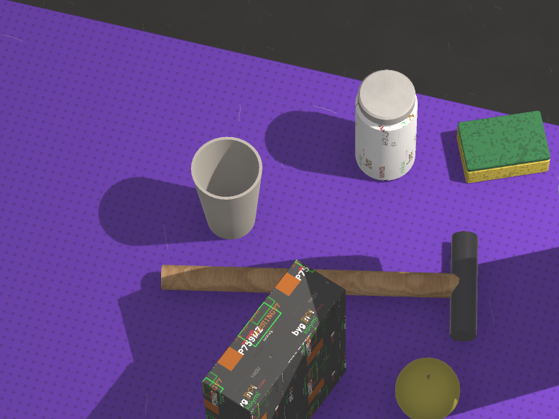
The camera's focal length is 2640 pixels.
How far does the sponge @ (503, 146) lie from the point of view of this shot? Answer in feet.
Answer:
8.8 ft.
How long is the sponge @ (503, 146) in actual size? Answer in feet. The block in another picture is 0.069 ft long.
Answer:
0.3 ft.
